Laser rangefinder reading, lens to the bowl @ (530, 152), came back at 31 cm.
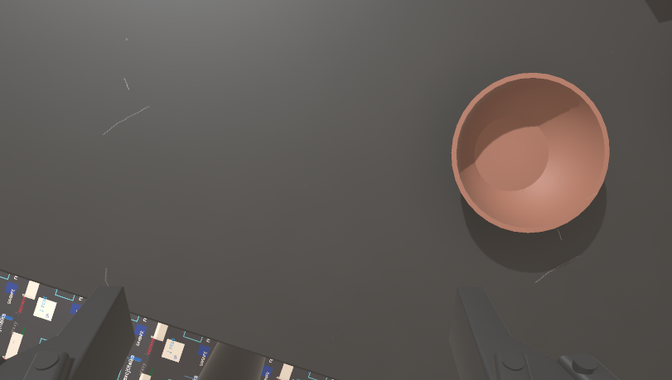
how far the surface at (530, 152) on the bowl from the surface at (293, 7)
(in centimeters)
I get 16.8 centimeters.
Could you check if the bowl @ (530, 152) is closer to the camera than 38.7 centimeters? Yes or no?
yes
